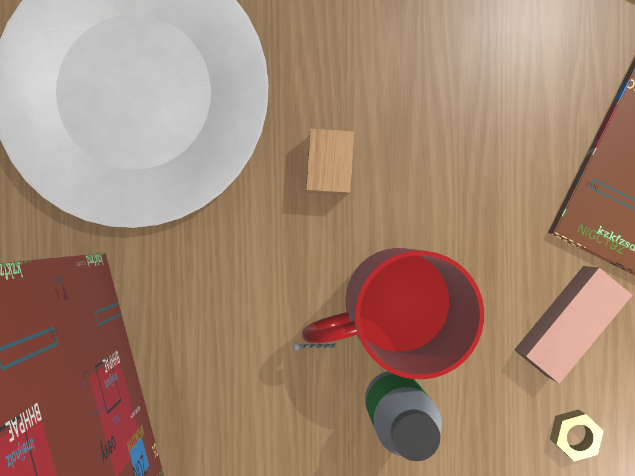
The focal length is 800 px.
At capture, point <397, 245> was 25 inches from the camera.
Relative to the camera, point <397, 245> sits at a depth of 25 inches.
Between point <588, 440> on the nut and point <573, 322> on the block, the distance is 3.9 inches.
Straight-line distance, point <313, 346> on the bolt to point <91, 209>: 7.9 inches.
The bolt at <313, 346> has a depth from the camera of 24.7 inches.
